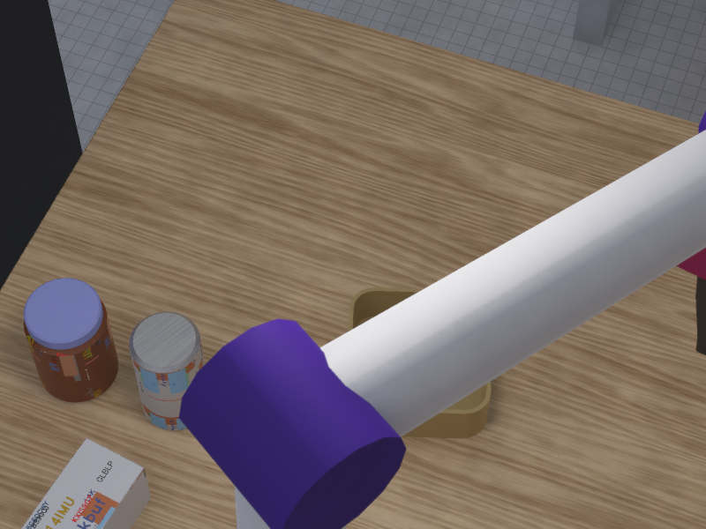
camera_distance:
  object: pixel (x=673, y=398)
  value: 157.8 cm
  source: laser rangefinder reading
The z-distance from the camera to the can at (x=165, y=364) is 145.8 cm.
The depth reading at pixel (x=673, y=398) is 157.8 cm.
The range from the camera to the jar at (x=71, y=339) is 147.9 cm.
